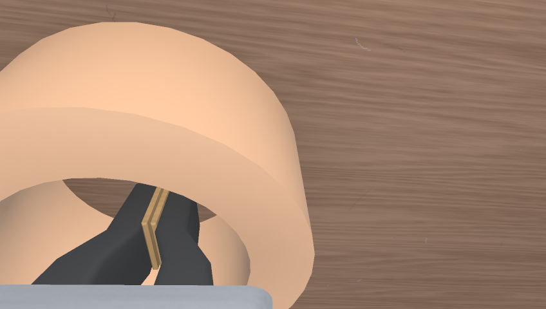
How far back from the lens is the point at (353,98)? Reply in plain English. It's 13.4 cm away.
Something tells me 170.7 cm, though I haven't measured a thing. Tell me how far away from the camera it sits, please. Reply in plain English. Roughly 13.4 cm.
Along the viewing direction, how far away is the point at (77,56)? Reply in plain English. About 9.3 cm.
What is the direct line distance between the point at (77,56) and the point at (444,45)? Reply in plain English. About 11 cm.
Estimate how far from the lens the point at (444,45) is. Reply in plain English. Estimated at 12.3 cm.
